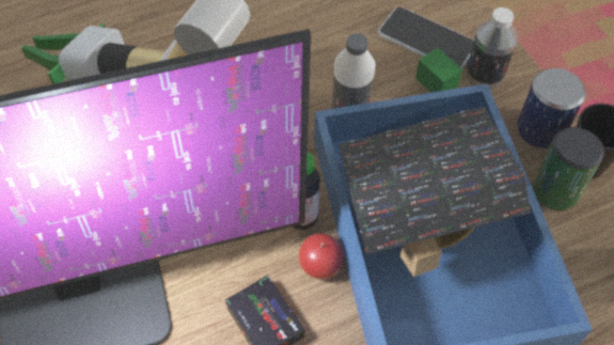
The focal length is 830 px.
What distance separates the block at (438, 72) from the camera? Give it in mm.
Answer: Close to 1267 mm.
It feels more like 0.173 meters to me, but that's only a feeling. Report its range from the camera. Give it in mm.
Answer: Close to 1267 mm.
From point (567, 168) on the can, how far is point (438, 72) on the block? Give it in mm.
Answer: Estimated: 260 mm.
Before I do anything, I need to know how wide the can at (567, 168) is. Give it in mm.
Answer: That'd be about 65 mm.
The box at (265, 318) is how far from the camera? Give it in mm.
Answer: Approximately 1062 mm.
